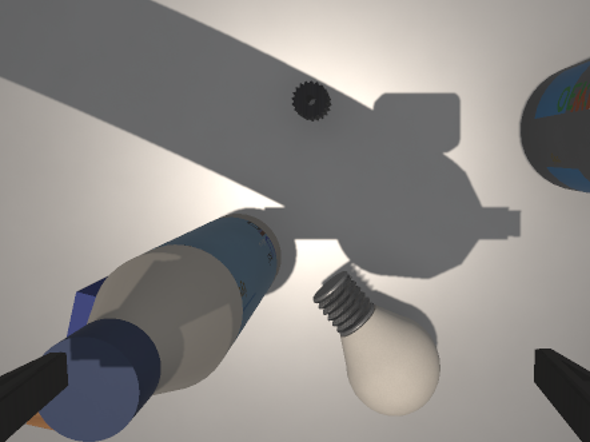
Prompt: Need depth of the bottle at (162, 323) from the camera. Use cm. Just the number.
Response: 14.7

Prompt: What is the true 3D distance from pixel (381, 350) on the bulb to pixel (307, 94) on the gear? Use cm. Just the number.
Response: 14.4

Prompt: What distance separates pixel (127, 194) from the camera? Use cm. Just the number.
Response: 28.1

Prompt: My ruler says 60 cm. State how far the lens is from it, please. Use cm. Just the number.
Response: 60

